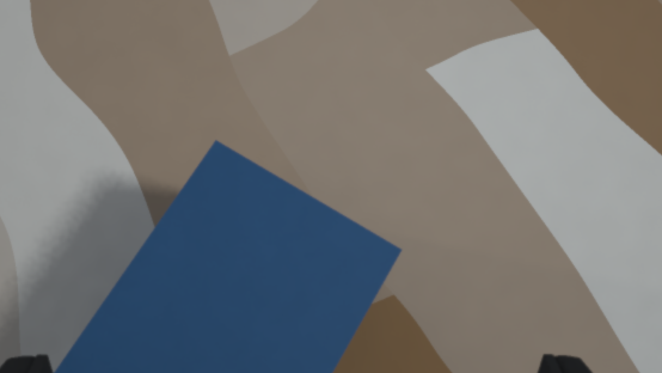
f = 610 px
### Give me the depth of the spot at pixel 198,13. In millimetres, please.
189 millimeters

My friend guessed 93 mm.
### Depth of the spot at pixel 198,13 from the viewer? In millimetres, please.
189 millimeters

